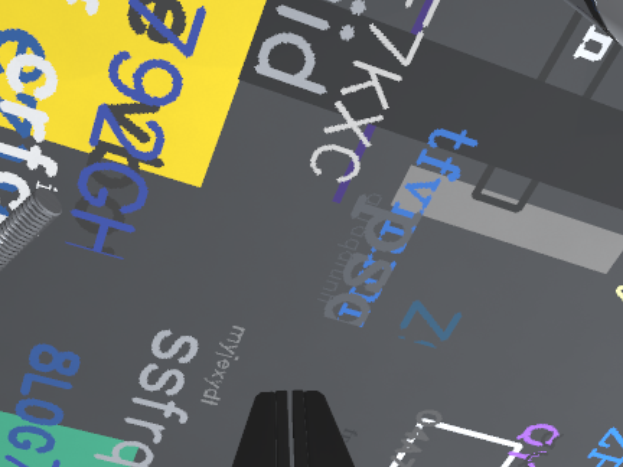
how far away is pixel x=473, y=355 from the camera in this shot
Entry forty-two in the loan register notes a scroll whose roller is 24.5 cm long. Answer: 33.3 cm
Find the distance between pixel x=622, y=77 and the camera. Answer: 27.6 cm
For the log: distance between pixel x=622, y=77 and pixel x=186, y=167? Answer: 14.8 cm
